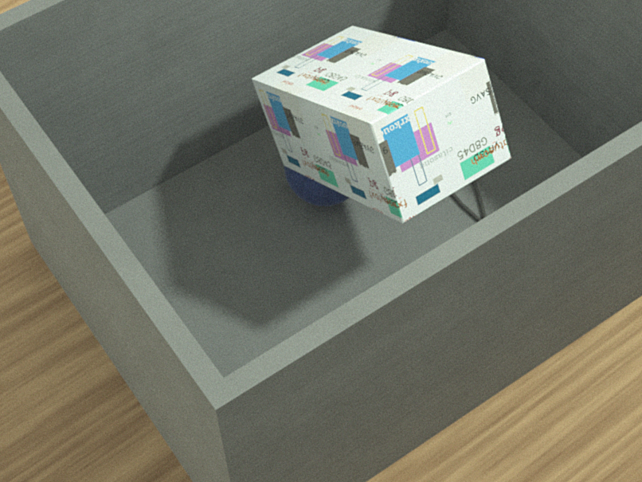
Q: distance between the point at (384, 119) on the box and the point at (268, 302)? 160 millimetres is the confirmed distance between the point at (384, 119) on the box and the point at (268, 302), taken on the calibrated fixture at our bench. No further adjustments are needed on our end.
Between the point at (384, 119) on the box and the point at (268, 302), the distance is 160 millimetres.

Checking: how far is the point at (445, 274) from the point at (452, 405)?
Straight-line distance, the point at (445, 274) to the point at (452, 405): 137 millimetres.

